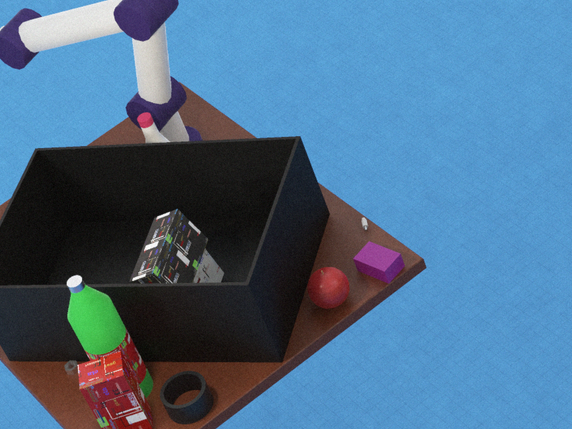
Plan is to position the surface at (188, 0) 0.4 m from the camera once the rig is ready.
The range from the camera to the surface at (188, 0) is 5.8 m.
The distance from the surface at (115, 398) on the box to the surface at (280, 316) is 0.4 m.
